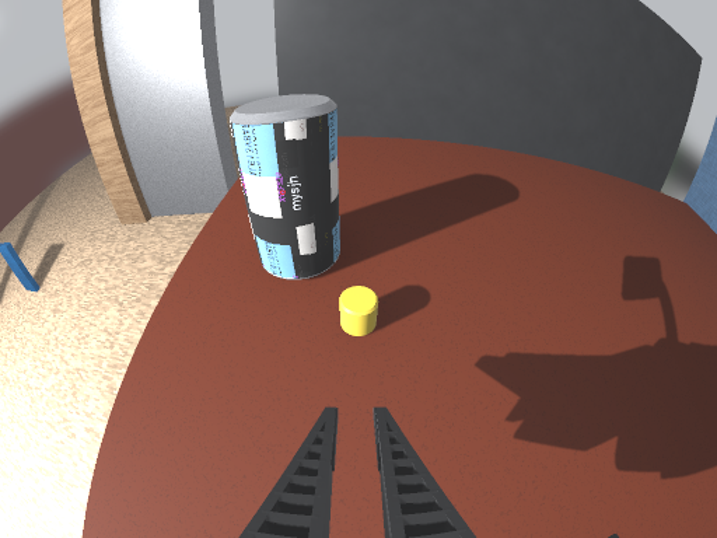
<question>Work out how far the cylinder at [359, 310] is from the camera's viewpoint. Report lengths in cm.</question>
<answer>16.3 cm</answer>
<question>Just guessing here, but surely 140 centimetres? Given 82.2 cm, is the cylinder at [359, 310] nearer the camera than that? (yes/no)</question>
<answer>Yes</answer>
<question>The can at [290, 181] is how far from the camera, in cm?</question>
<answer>15.5 cm</answer>
